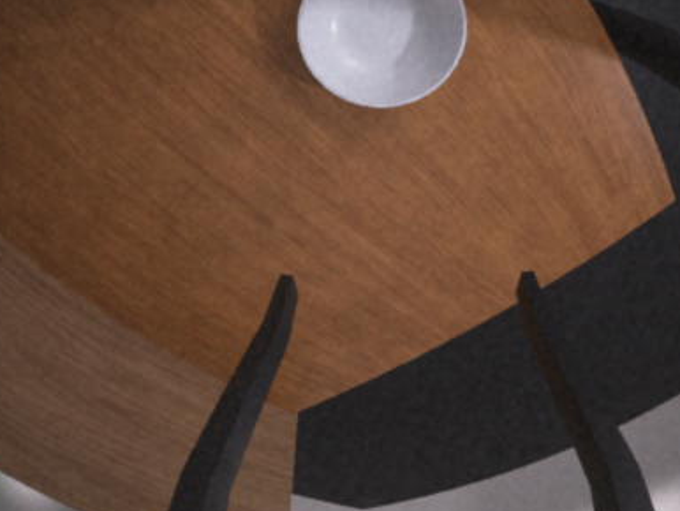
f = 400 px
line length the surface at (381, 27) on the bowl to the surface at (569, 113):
22cm
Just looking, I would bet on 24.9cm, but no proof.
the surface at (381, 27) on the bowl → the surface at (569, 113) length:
22cm
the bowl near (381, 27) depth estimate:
31.9cm
